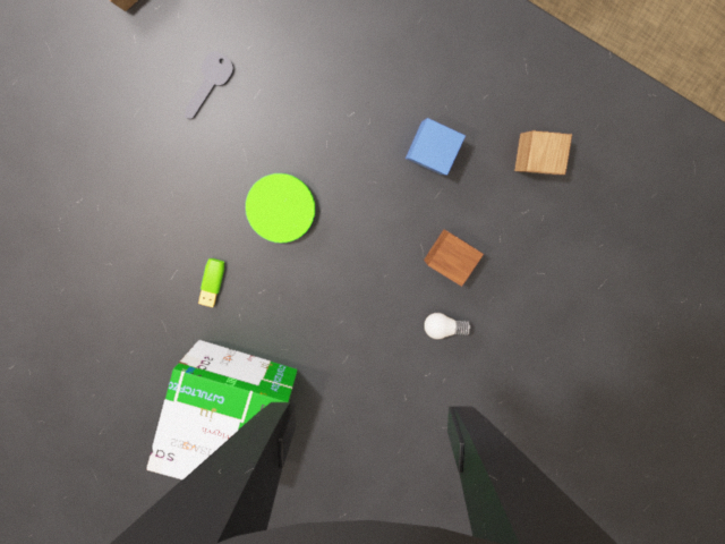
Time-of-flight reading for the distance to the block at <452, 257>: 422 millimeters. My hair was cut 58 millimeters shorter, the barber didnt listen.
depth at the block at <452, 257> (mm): 422
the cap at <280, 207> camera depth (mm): 423
